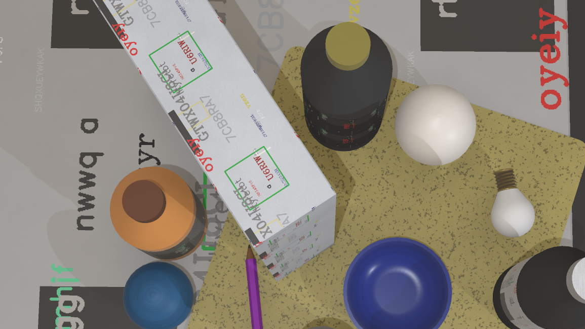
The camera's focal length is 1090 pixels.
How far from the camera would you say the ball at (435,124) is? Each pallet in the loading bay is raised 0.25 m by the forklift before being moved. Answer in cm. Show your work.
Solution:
True size ≈ 6.5 cm
Edges: (406, 153), (463, 96)
Size in the image = √((463 − 406)² + (153 − 96)²) = 81 px
Depth = focal length × true size / size in the image = 1090 × 6.5 / 81 = 87.5 cm
